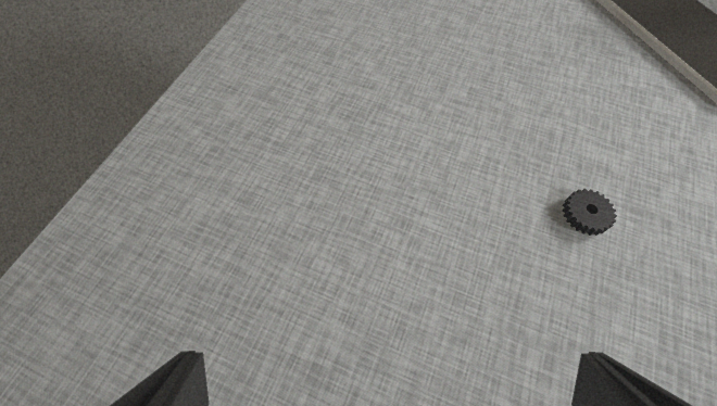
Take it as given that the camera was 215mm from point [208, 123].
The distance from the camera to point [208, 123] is 215mm.
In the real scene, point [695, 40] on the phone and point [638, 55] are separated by 36mm, point to point.
